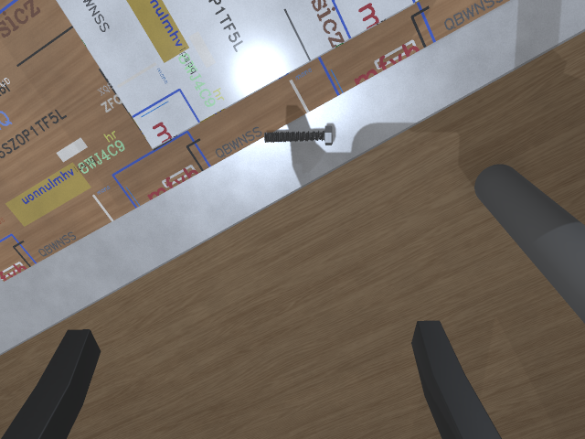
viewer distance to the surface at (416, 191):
99 cm
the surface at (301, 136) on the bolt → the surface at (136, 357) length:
106 cm
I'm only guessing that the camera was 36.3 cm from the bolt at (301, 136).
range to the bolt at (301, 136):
33.6 cm
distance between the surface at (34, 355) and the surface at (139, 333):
31 cm
